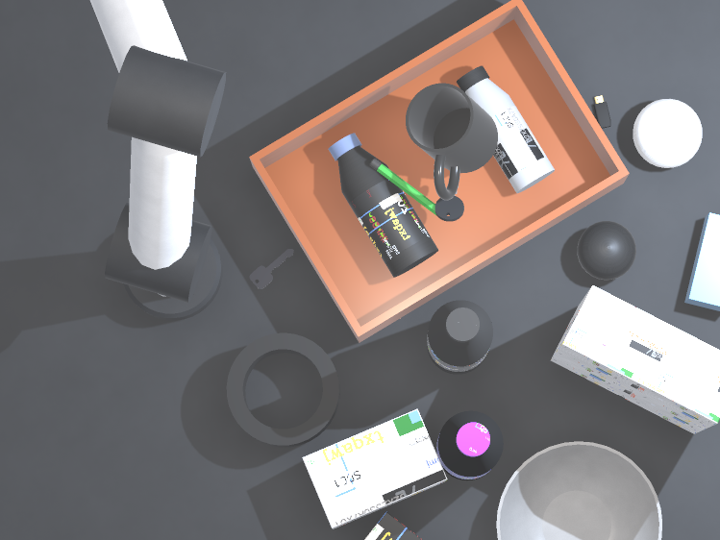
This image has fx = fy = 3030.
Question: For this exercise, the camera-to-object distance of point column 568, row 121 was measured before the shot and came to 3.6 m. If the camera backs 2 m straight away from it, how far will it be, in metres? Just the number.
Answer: 5.6

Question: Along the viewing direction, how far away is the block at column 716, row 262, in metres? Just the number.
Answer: 3.53

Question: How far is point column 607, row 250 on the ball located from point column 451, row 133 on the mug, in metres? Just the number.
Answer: 0.23

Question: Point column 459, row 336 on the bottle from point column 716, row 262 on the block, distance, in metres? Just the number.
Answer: 0.4

